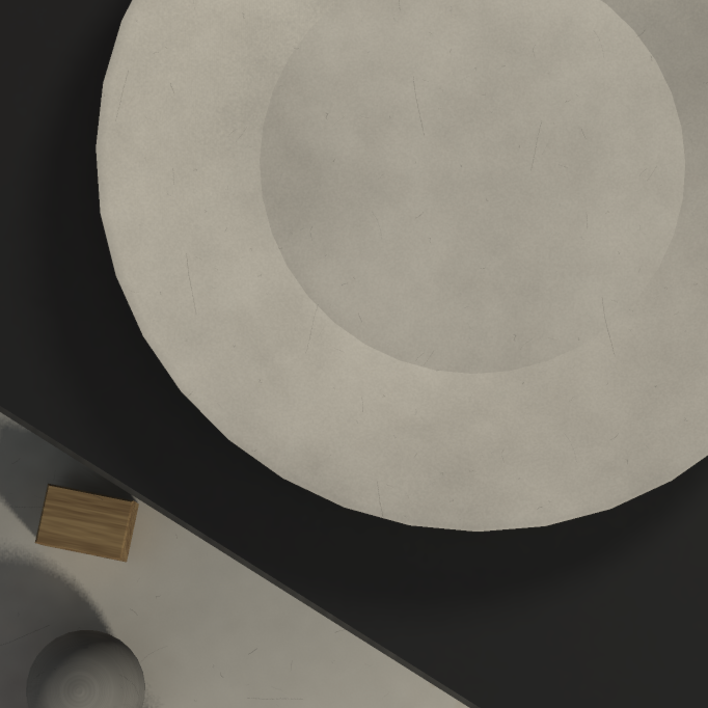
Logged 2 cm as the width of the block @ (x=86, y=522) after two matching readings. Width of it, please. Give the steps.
Physical size ≈ 2.0 cm (as stated)
There's nothing to calculate: the width is 2.0 cm.
